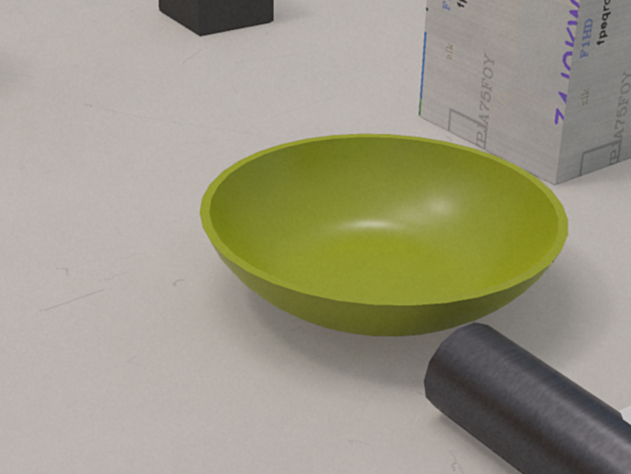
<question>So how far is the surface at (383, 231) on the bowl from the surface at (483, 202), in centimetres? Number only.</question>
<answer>3.5</answer>
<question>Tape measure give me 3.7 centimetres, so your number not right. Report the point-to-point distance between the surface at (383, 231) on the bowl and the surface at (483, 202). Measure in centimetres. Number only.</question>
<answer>3.7</answer>
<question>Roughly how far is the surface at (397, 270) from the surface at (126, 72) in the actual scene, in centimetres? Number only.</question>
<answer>22</answer>
